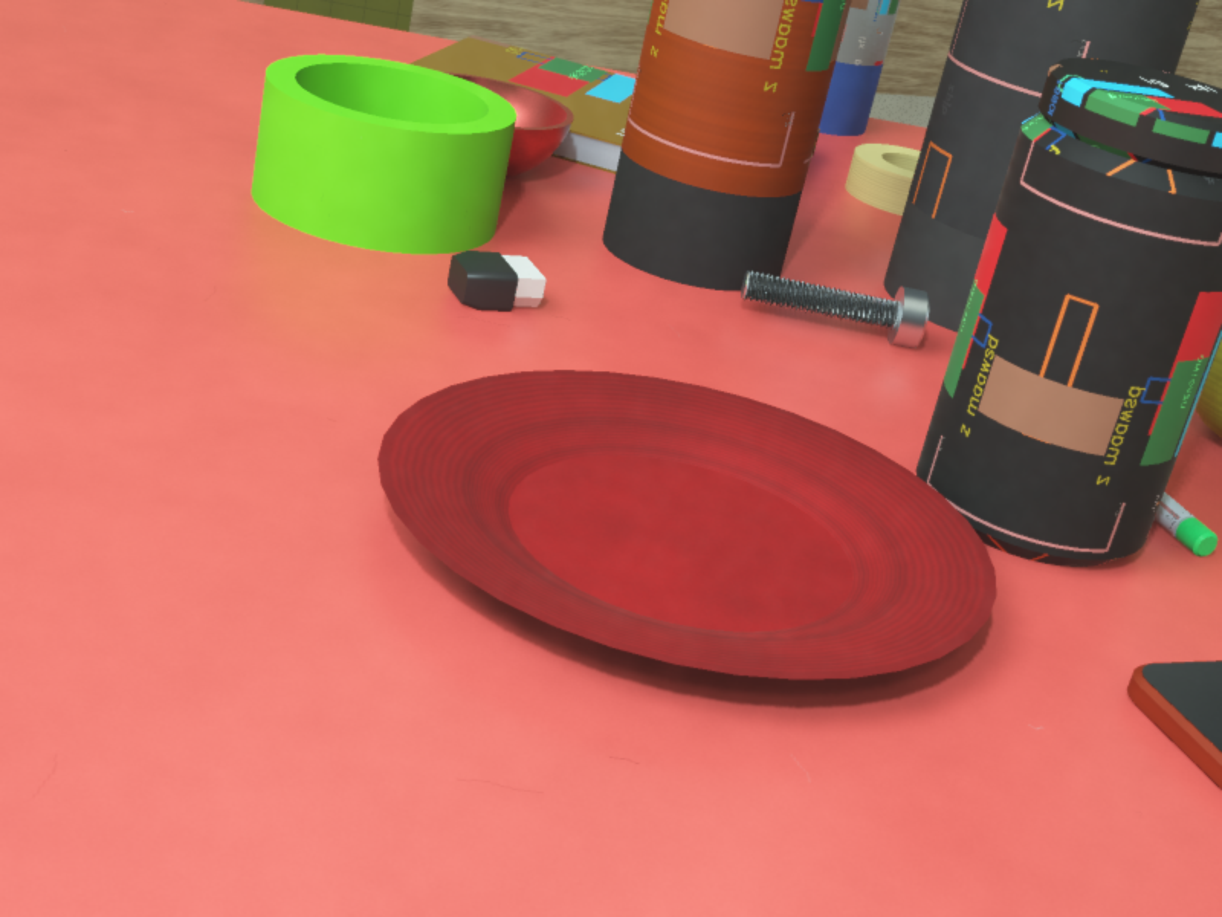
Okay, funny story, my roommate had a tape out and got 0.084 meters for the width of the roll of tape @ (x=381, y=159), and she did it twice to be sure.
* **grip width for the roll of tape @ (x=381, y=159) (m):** 0.084
